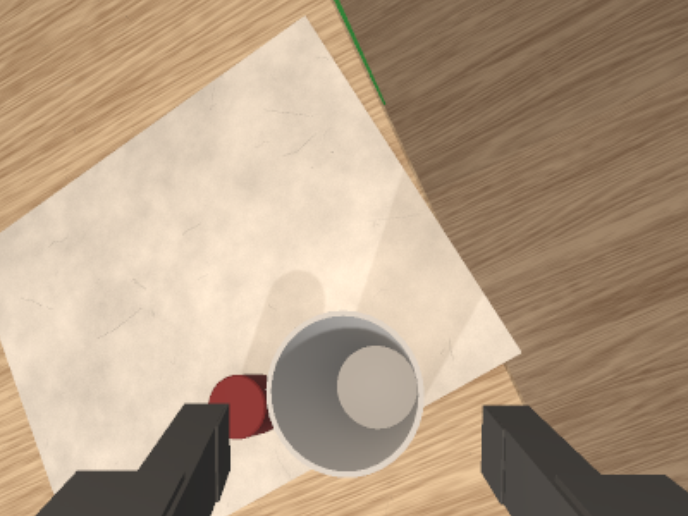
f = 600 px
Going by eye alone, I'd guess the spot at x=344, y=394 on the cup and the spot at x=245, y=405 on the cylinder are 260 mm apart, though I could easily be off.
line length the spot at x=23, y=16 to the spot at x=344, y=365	460 mm
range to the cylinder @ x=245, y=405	396 mm
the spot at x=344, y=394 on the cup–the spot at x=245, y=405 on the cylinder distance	70 mm
